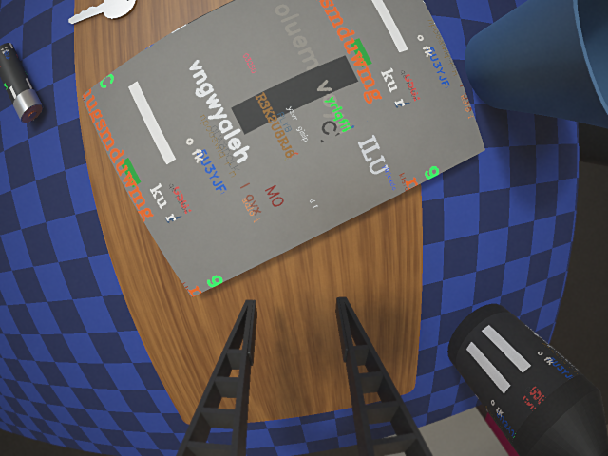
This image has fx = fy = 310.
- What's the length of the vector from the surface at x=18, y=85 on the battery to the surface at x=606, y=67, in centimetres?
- 35.9cm.
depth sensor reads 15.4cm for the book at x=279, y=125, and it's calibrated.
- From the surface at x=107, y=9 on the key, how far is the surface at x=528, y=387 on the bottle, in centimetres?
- 34.7cm.
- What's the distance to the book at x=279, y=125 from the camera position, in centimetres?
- 15.4cm.
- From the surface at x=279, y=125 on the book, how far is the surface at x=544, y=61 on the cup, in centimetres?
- 13.5cm.
